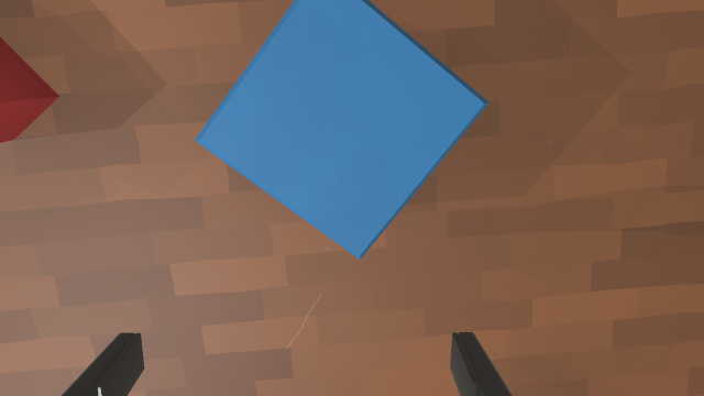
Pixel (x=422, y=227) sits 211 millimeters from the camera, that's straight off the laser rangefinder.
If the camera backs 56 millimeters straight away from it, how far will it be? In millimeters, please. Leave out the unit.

267

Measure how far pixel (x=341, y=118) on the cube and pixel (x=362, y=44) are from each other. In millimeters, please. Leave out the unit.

20

